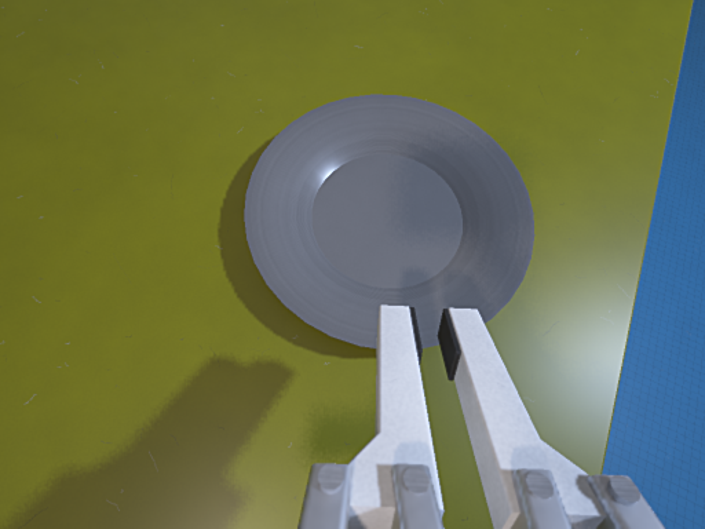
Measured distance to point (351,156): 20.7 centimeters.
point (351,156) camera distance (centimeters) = 20.7
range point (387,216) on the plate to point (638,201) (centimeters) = 14.8
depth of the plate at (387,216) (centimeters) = 19.5
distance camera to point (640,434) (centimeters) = 89.8
